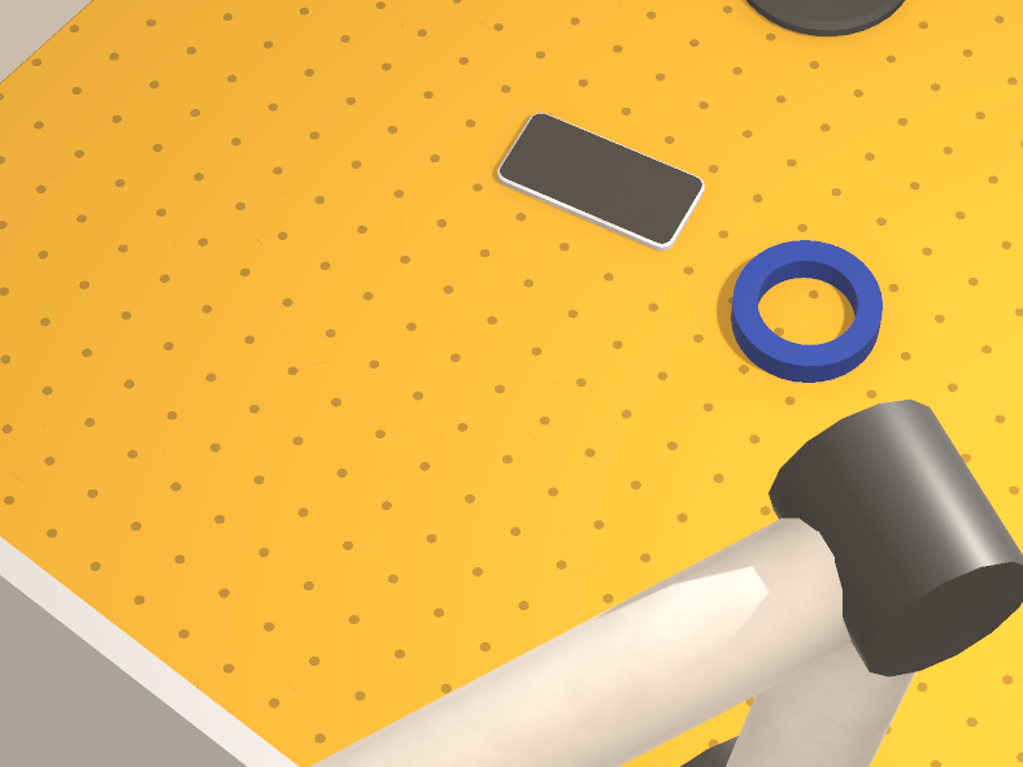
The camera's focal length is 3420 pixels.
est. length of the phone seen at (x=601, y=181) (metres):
0.15
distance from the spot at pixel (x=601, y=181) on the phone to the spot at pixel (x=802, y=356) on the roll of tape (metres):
0.23
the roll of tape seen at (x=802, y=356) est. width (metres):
0.11
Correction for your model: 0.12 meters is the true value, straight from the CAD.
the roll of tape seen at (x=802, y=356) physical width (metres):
0.12
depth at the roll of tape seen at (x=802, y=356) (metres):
2.71
